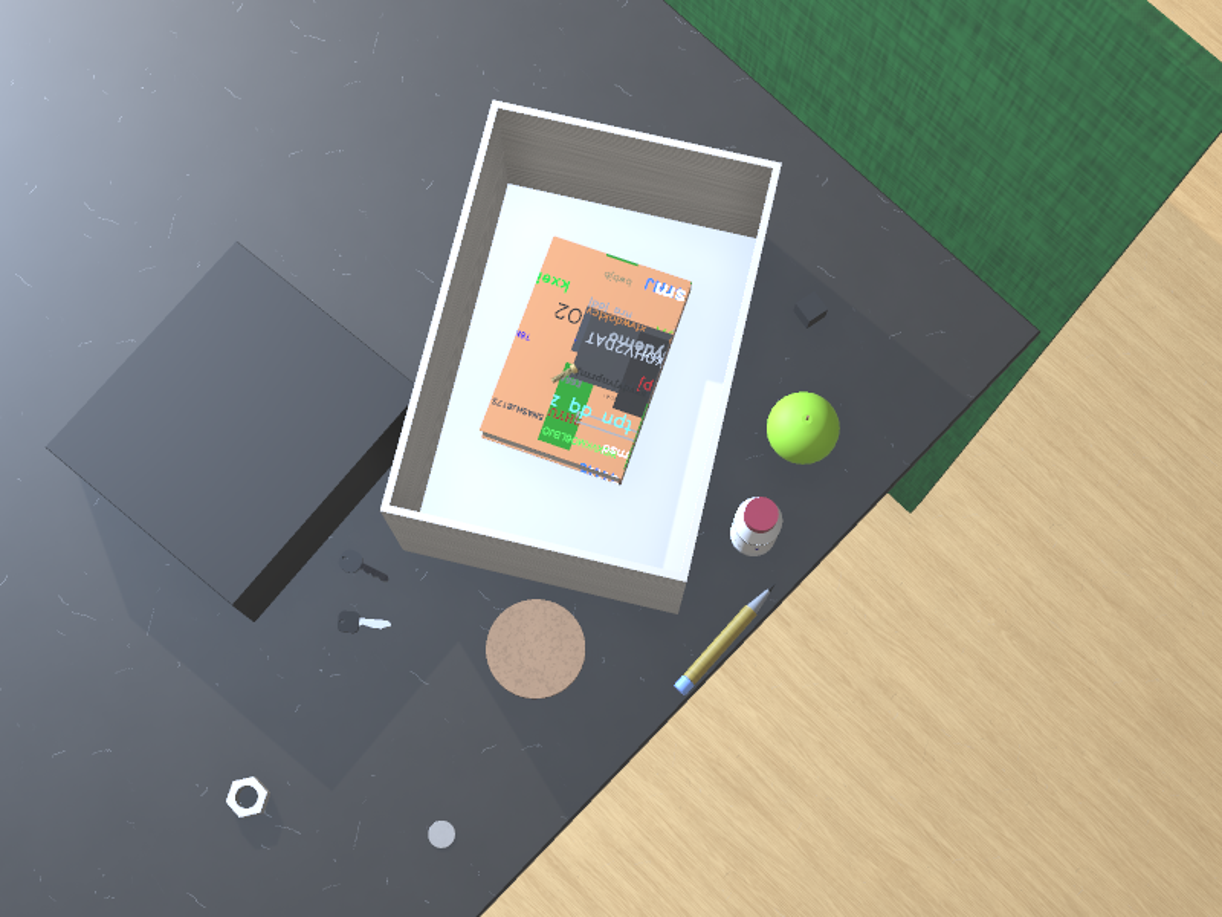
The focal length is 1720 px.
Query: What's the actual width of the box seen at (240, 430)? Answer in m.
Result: 0.24 m
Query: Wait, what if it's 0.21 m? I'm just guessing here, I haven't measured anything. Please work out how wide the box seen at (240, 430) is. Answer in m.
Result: 0.24 m
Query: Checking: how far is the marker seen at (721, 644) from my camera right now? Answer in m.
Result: 1.55 m
